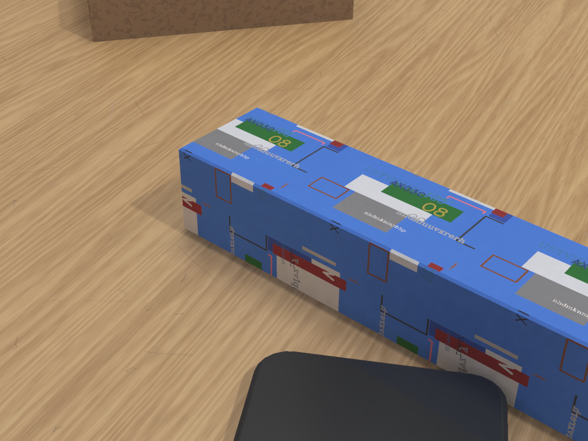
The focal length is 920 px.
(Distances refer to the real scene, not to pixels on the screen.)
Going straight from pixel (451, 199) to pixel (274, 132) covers 2.9 in.
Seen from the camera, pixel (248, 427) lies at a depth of 10.3 in.
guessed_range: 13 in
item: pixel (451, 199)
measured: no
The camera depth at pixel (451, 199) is 12 in.
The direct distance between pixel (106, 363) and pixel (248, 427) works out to 2.3 in.
